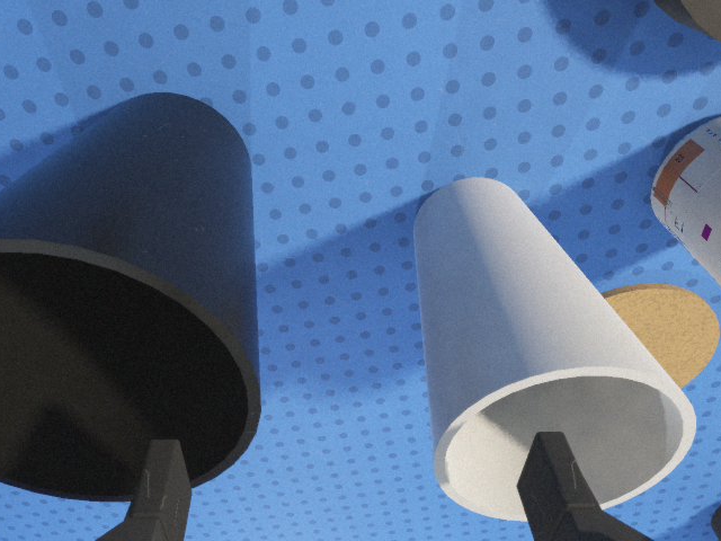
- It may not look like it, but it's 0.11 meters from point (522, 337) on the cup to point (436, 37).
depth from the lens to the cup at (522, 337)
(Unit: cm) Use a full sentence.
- The cup at (522, 337) is at a depth of 14.3 cm.
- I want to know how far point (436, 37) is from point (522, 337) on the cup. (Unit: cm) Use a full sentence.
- Measured point to point, point (522, 337) on the cup and point (436, 37) are 11 cm apart.
